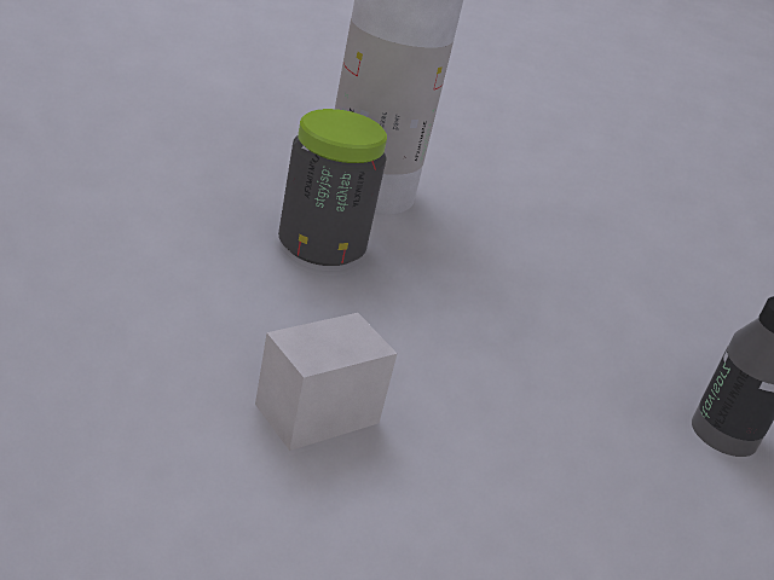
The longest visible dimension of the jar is 121 millimetres.
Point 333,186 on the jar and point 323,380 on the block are 202 millimetres apart.
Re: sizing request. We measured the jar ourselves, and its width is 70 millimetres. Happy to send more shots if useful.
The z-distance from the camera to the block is 527 millimetres.
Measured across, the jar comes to 70 millimetres.
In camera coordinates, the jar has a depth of 682 millimetres.
